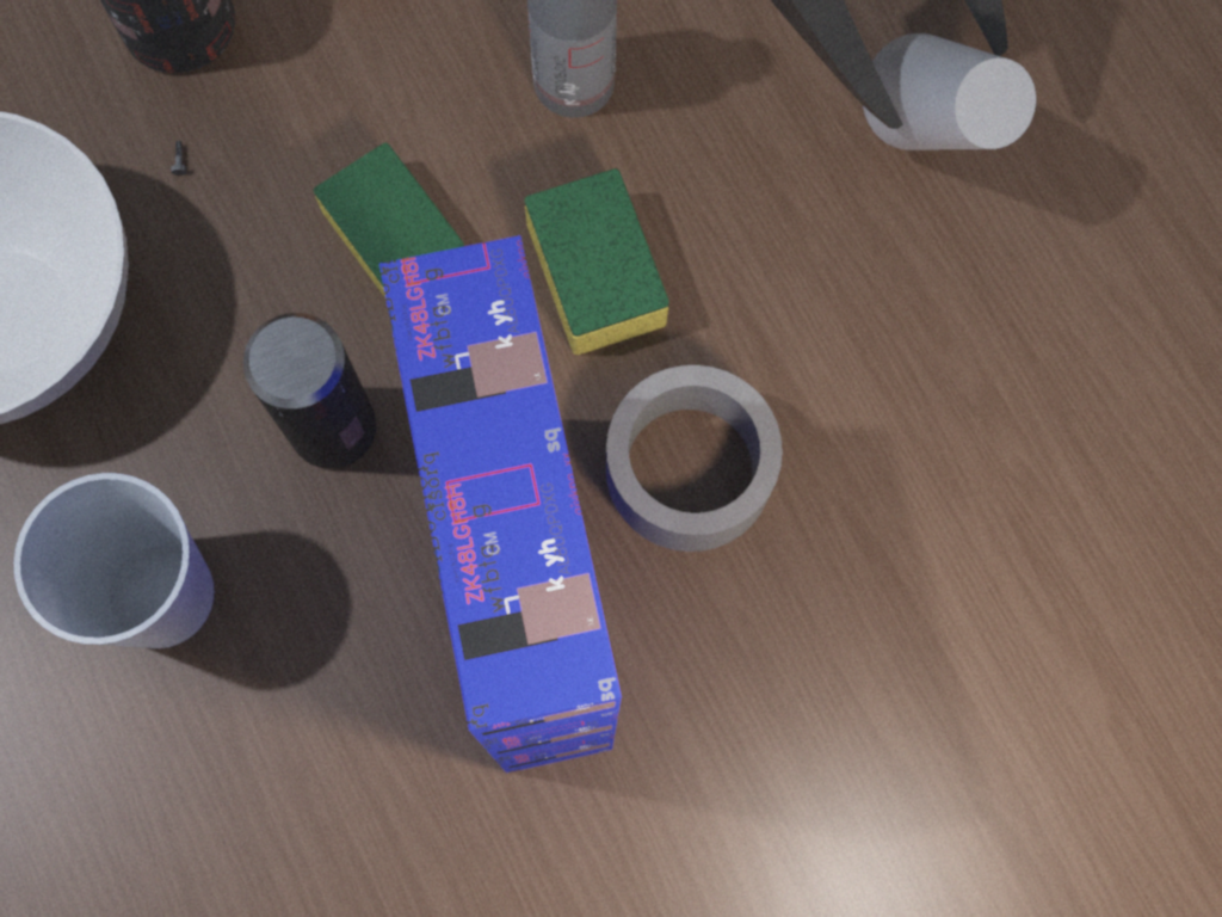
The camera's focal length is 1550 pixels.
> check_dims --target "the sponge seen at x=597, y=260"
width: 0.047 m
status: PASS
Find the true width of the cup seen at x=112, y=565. About 0.072 m.
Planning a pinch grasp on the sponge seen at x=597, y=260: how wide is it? 0.047 m.
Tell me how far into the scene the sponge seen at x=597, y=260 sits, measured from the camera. About 0.689 m.
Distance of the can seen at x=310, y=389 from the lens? About 0.599 m.
